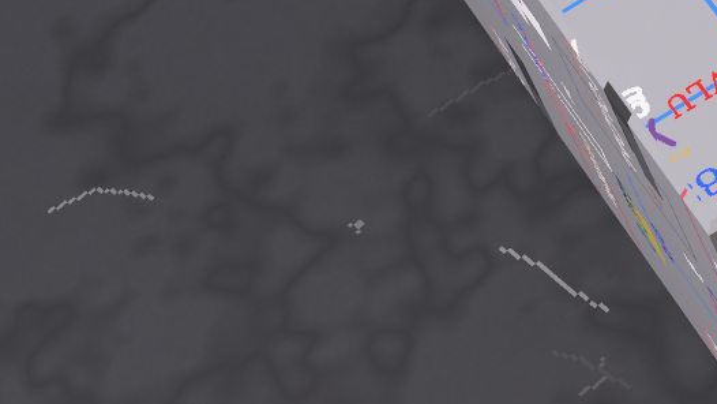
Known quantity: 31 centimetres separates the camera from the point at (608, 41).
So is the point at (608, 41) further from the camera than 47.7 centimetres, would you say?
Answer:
No
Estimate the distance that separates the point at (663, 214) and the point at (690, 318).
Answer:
3.5 centimetres
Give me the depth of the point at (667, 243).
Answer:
33.3 centimetres
